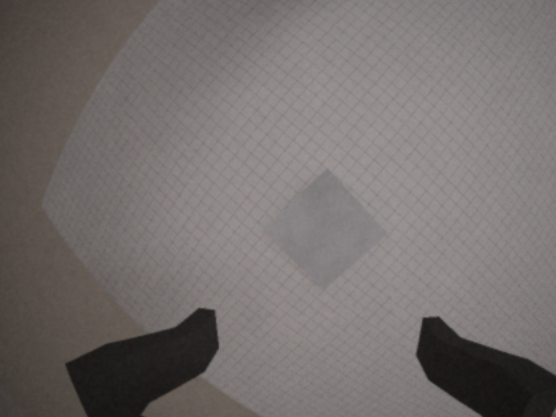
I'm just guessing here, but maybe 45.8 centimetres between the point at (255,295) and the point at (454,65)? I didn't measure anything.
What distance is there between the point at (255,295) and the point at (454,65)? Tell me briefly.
Estimated: 38.2 centimetres.
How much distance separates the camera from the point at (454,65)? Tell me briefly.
Around 27.7 centimetres.
